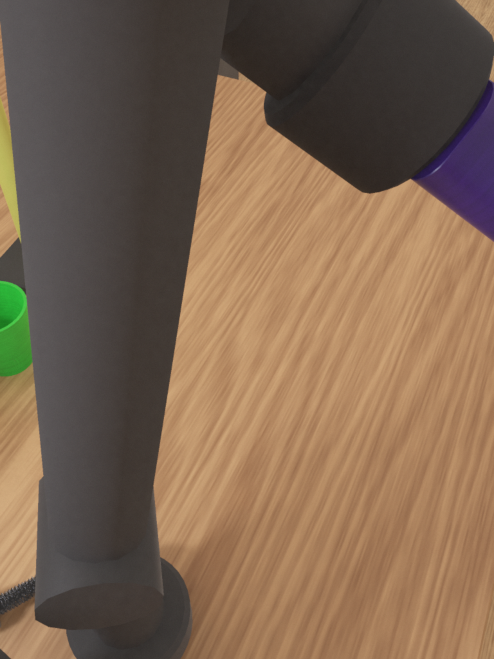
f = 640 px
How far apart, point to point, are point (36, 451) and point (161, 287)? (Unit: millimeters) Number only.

450

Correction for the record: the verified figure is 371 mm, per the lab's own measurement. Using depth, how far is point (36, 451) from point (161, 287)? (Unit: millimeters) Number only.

371

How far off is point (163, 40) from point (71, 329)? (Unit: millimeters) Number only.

80

